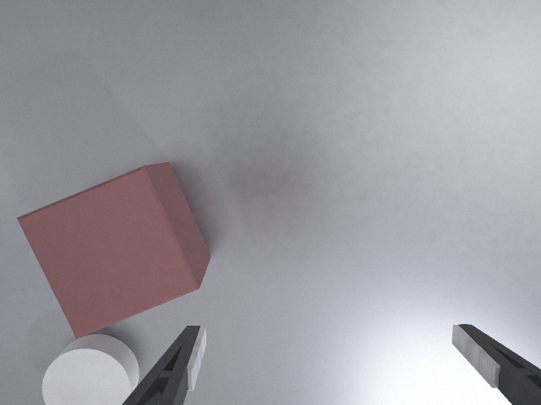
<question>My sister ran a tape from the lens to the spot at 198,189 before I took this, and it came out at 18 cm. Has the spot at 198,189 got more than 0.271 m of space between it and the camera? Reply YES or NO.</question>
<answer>NO</answer>
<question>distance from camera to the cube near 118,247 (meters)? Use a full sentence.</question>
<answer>Measured from the camera, the cube near 118,247 is 0.138 m away.</answer>
